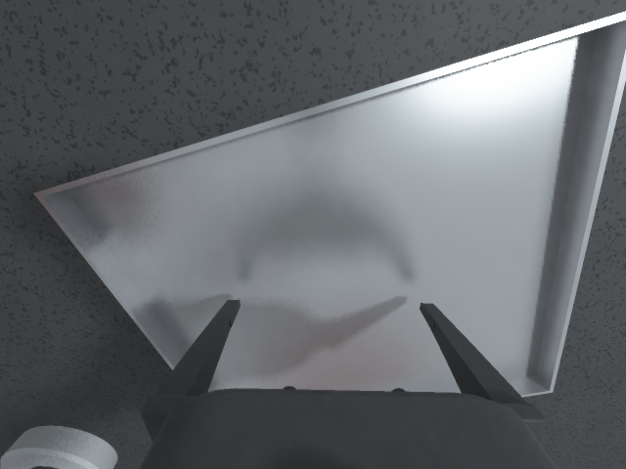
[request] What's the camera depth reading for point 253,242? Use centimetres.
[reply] 14.6 cm
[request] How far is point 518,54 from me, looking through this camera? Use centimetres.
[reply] 10.7 cm
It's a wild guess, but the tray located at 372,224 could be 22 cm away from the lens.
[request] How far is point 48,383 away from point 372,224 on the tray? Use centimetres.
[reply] 28.9 cm
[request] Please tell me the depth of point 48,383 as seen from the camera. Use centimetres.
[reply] 20.5 cm
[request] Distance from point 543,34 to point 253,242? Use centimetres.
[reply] 16.5 cm
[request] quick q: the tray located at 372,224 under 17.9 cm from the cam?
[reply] yes
